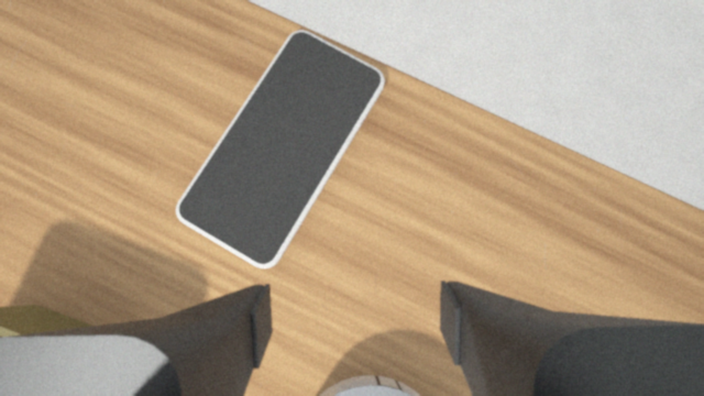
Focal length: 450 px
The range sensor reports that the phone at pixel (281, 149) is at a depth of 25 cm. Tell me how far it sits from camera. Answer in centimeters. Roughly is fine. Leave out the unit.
25
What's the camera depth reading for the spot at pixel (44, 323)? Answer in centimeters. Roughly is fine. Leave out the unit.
21
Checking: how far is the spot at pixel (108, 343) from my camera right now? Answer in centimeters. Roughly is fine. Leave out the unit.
6
